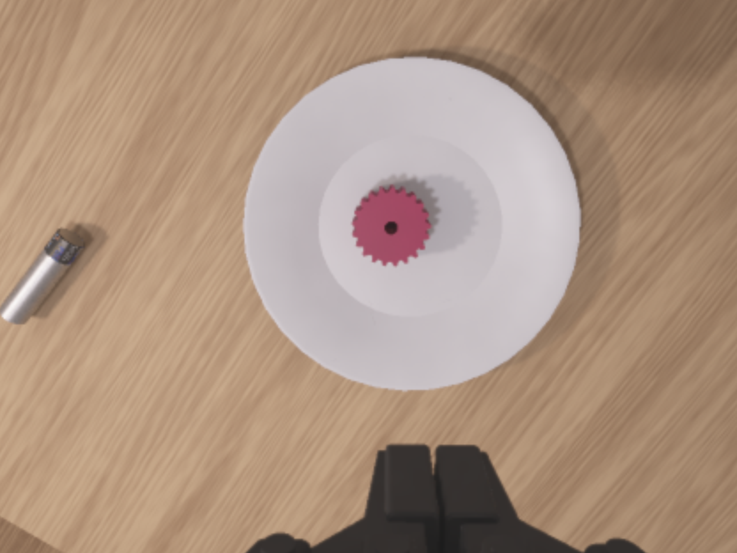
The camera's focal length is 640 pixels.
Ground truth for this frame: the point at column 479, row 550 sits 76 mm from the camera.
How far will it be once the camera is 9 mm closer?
67 mm

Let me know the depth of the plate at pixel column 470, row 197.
330 mm

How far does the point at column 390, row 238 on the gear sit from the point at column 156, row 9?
162 mm

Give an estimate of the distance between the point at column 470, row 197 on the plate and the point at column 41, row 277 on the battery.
224 mm

